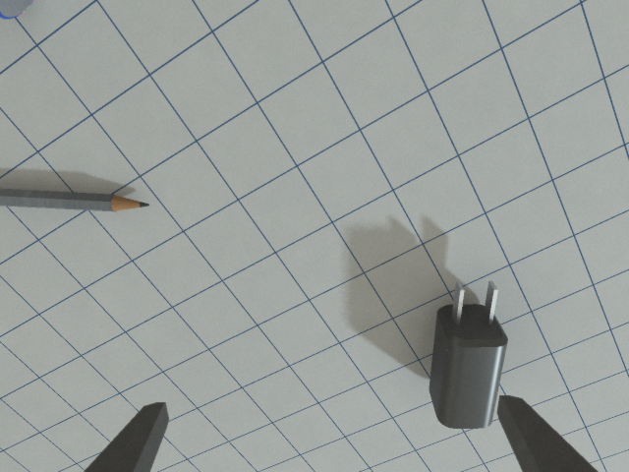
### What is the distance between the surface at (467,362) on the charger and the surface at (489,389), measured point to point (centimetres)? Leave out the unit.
1.8

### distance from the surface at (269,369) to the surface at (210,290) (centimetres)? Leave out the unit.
4.9

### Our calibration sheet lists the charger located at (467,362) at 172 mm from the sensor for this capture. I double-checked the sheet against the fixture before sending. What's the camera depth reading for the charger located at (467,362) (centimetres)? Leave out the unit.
17.2

